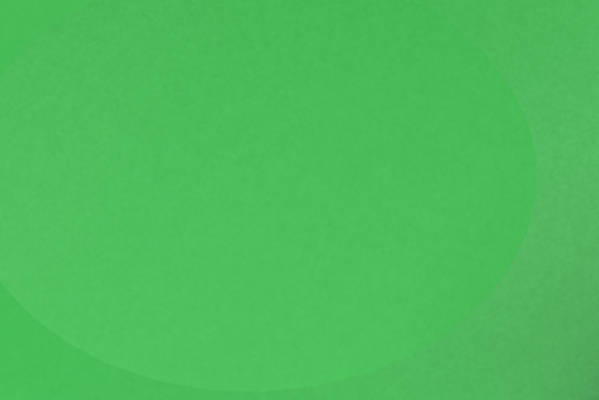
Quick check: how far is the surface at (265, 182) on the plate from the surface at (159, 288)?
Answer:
1.4 inches
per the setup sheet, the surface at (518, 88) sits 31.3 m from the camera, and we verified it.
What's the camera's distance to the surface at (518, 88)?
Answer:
I think there's been a mix-up: it looks like 31.3 inches, not 31.3 m.
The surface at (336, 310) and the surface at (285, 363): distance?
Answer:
0.7 inches
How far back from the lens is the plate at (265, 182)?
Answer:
30.7 inches
